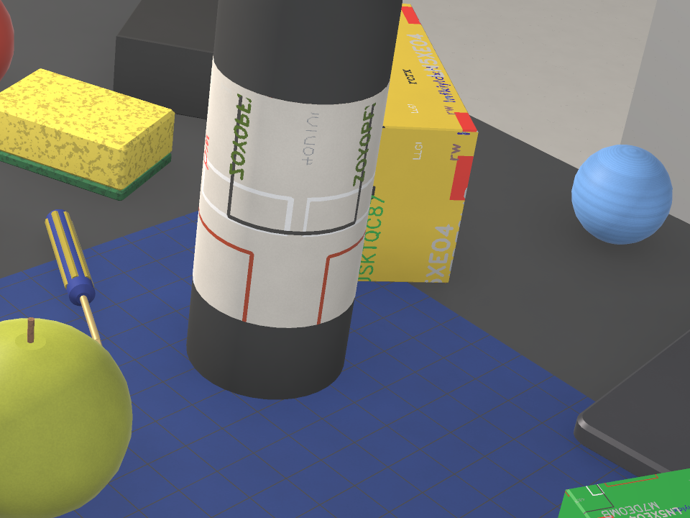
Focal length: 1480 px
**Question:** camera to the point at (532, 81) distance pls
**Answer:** 3349 millimeters

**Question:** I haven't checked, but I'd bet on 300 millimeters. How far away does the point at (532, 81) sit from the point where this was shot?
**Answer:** 3349 millimeters

